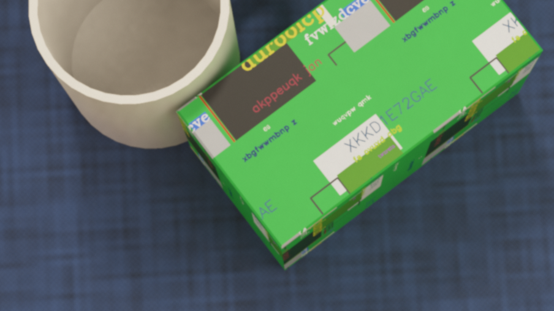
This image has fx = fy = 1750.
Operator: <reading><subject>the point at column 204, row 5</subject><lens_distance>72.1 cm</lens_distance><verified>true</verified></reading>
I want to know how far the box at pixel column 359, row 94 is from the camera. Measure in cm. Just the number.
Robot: 63.6
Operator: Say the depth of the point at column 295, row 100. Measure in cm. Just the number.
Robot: 63.6
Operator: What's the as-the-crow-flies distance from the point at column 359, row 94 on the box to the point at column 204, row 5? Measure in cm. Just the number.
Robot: 11.1
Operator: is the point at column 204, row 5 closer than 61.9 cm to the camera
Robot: nope
